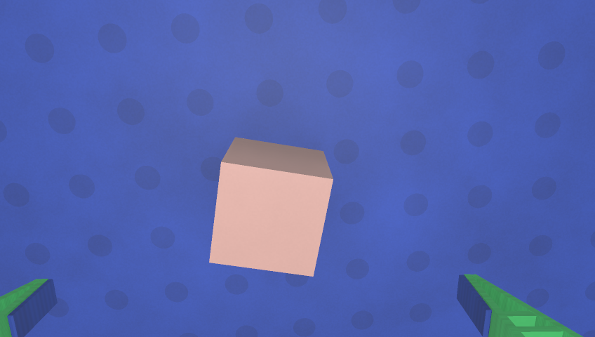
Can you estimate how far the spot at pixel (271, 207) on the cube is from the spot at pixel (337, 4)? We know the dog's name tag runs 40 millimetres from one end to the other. 85 millimetres
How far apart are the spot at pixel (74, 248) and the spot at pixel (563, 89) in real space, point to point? 231 millimetres
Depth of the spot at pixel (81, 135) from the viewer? 171 millimetres
